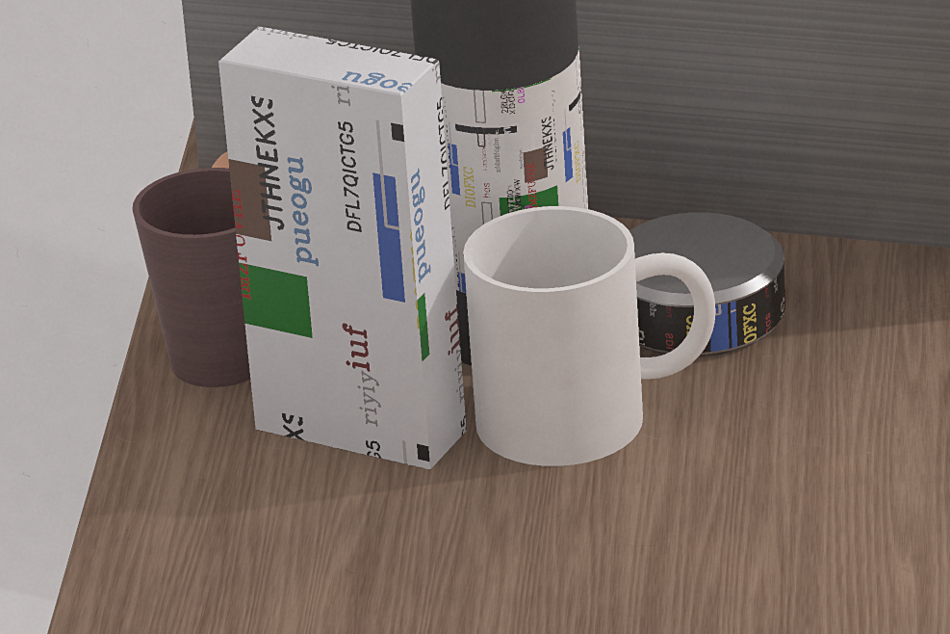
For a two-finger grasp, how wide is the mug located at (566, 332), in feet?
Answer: about 0.4 ft
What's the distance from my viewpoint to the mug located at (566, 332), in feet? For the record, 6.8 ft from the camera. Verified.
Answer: 6.8 ft
